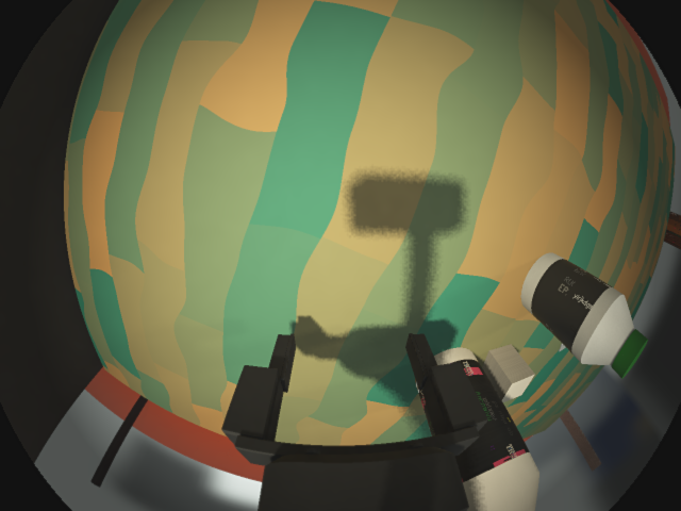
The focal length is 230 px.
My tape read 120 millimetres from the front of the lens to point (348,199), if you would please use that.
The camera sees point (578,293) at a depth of 89 millimetres.
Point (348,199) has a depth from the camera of 120 millimetres.
